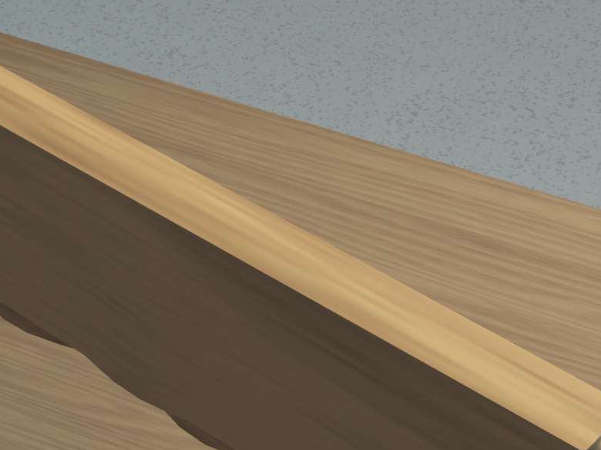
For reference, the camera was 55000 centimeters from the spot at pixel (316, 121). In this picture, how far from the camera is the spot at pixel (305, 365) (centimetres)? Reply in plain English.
I'd estimate 71 centimeters.
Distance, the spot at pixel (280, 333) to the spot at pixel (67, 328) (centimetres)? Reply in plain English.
10 centimeters or so.
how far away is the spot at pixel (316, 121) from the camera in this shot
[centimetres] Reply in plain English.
55000 centimeters can't be right. It looks like about 249 centimeters.
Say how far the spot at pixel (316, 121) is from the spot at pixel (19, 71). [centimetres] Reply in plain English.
137 centimeters
